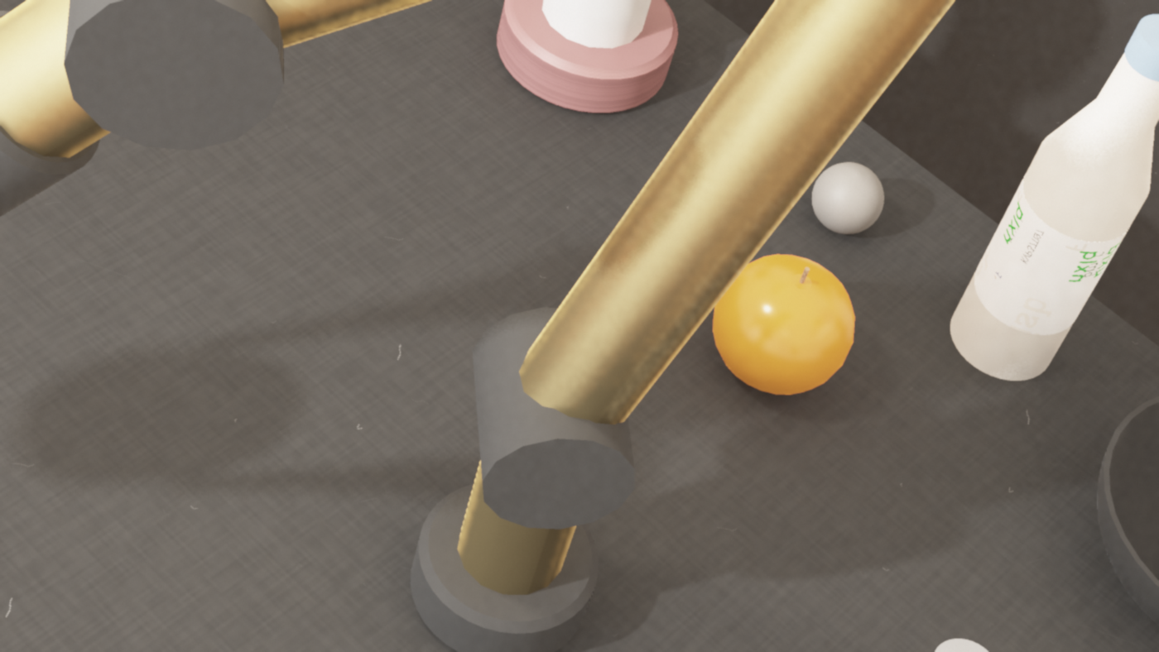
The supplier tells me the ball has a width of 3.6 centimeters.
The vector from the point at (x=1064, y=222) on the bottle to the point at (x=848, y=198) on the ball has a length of 13.2 centimeters.
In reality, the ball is 3.6 centimeters wide.
